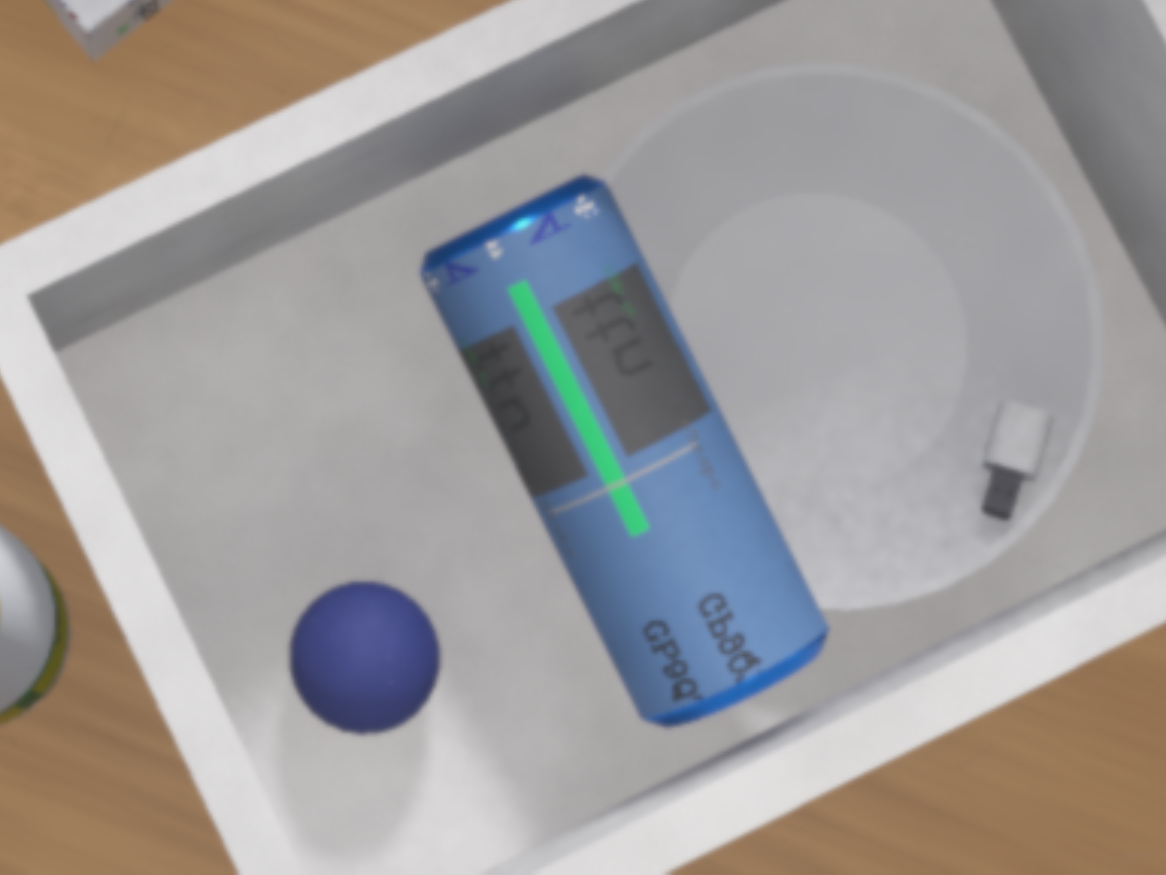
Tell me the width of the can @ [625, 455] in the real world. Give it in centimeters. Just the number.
5
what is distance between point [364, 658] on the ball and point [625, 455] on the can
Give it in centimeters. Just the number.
9
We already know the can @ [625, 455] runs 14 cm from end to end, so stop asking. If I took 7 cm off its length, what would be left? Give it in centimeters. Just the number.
7
